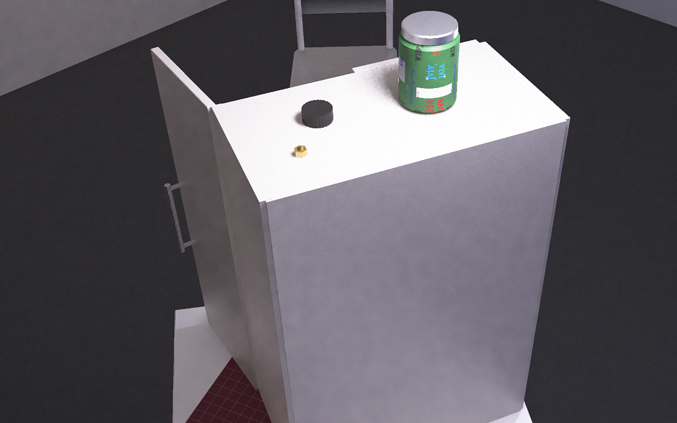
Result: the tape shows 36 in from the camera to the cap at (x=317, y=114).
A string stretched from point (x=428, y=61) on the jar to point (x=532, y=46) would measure 109.8 in.
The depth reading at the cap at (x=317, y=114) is 36 in.
